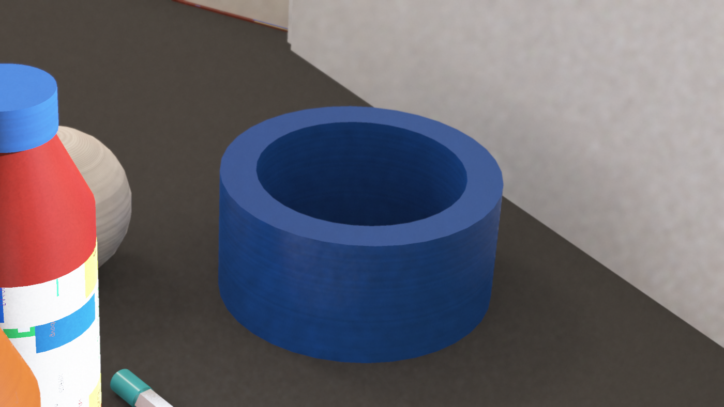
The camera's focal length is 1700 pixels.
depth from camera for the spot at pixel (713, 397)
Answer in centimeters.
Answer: 58.4
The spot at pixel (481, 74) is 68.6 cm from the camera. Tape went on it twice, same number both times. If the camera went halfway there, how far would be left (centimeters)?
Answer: 34.3
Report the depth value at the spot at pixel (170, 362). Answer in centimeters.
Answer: 58.3
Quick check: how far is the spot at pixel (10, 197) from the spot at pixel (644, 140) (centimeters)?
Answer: 24.6
